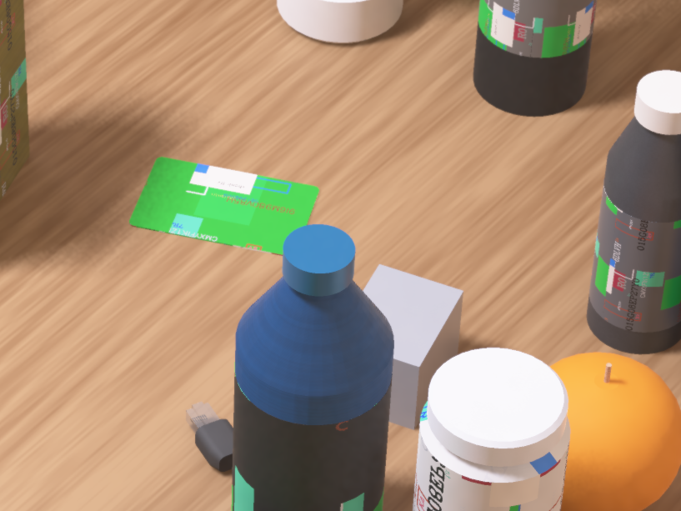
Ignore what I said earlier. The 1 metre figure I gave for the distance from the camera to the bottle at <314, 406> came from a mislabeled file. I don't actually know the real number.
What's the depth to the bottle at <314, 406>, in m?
1.3 metres
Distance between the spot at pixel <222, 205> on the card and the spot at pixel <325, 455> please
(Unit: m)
0.3 metres
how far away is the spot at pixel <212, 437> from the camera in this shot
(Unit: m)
1.4 metres
